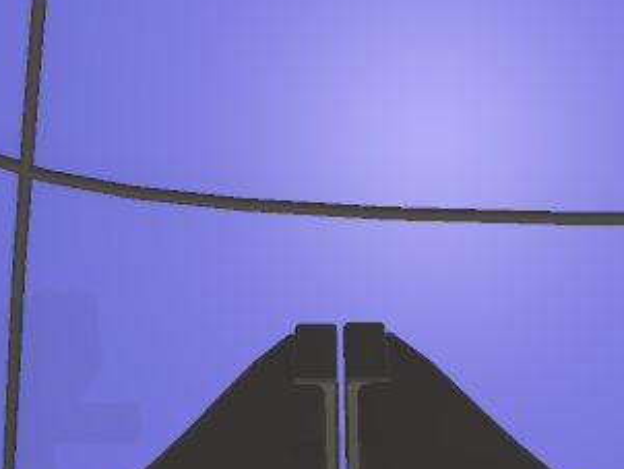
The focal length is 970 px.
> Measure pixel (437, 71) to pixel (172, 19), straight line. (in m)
~0.071 metres
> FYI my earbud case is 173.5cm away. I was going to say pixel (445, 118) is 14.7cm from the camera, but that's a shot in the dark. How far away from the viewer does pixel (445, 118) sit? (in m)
~0.258 metres
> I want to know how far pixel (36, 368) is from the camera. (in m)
~0.293 metres
